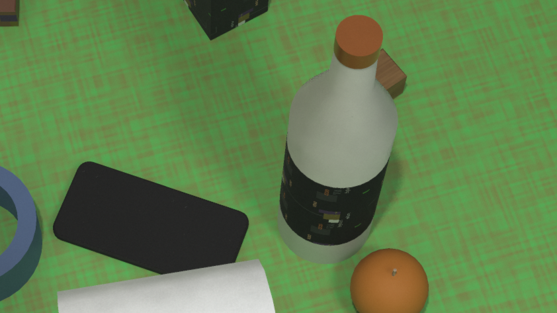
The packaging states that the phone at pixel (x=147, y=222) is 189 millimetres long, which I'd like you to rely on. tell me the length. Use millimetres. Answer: 189 millimetres
